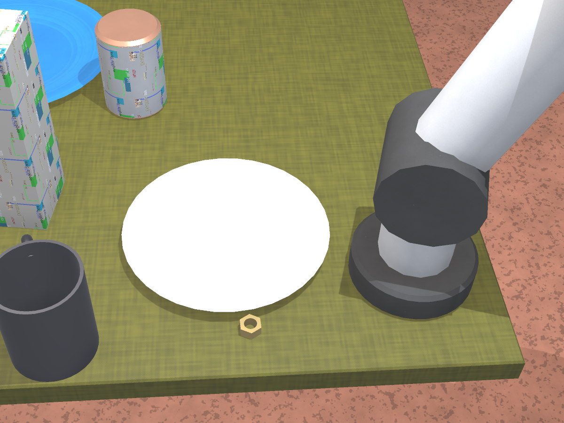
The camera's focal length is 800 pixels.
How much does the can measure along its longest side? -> 0.126 metres
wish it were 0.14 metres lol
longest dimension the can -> 0.126 metres
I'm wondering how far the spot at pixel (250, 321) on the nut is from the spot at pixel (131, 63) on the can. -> 0.335 metres
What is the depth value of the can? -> 0.9 metres
